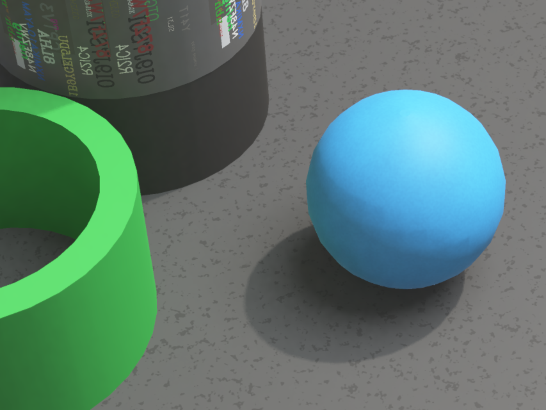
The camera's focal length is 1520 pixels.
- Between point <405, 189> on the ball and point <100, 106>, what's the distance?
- Roughly 0.104 m.
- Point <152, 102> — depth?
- Around 0.458 m.
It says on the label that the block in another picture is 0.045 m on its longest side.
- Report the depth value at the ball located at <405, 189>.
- Depth: 0.407 m.
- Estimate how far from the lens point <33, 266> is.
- Approximately 0.463 m.
